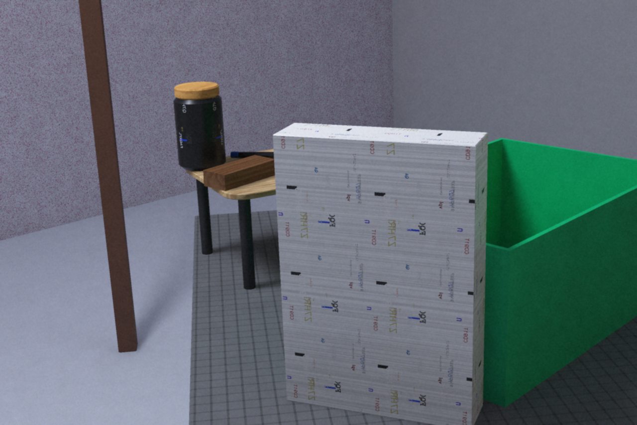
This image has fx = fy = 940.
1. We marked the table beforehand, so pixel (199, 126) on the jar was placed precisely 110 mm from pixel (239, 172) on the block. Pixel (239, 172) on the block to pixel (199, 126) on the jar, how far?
110 mm.
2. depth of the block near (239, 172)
1254 mm.
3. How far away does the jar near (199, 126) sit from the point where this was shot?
1315 mm.
